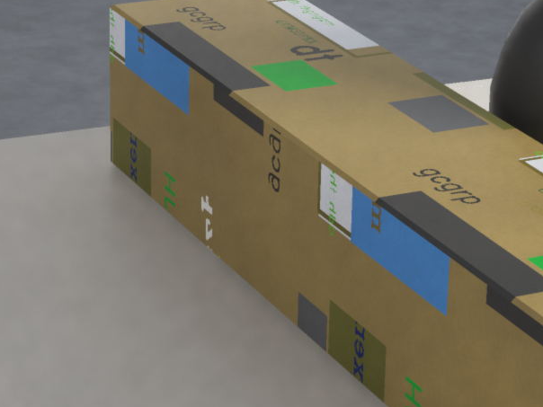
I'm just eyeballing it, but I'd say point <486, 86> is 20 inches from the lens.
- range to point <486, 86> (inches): 23.1
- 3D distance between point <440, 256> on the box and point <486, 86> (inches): 8
